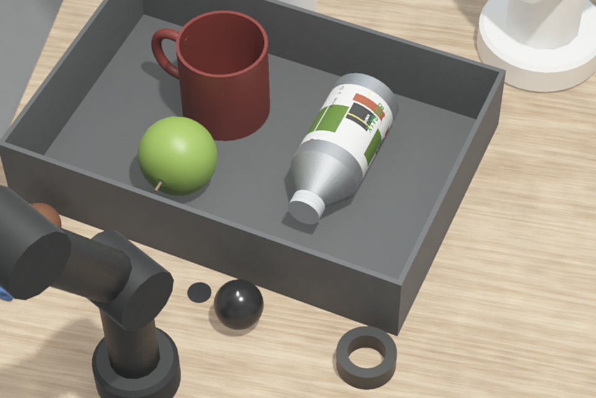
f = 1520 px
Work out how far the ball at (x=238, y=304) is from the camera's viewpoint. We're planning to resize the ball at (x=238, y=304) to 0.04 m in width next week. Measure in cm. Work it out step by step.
Real span ≈ 4.2 cm
Edge pixels: (213, 304), (263, 304)
Apparent span = 263 - 213 = 50 px
Depth = focal length × real span / apparent span = 1520 × 4.2 / 50 = 127.7 cm
